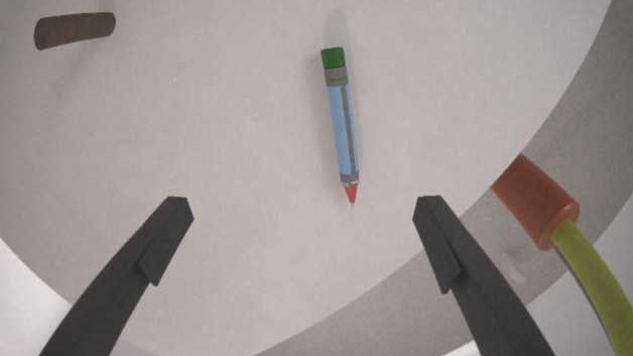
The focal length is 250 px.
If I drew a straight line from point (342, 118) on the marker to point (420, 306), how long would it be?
246.3cm
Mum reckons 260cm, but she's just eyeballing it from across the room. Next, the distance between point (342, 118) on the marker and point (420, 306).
246.3cm
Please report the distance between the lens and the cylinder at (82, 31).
9.4cm
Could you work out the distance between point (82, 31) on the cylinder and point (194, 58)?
9.4cm
